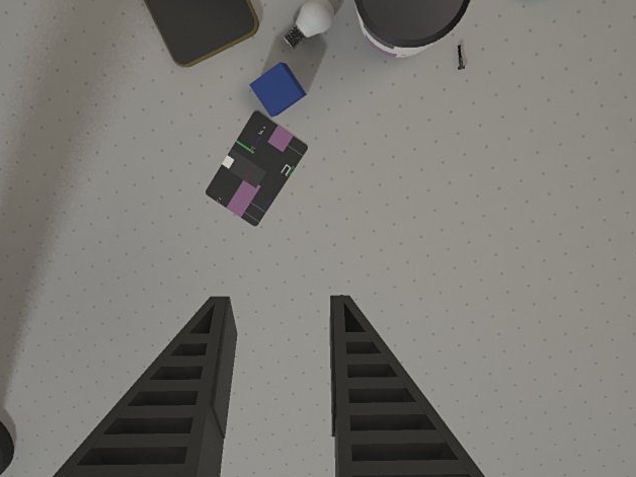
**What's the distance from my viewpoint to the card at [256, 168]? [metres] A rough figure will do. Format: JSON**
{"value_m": 0.44}

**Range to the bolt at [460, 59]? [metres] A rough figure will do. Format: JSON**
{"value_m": 0.4}

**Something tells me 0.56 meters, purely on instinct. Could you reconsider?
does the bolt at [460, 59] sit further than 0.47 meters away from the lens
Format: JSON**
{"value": false}

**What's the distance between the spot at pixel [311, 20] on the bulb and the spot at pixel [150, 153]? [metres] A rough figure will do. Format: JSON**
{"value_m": 0.18}

